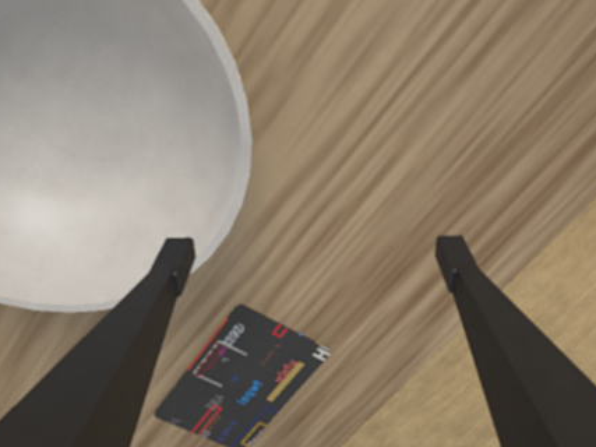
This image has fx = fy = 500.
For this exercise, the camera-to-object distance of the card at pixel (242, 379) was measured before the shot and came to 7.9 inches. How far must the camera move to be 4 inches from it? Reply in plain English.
It works out to 3.9 inches.

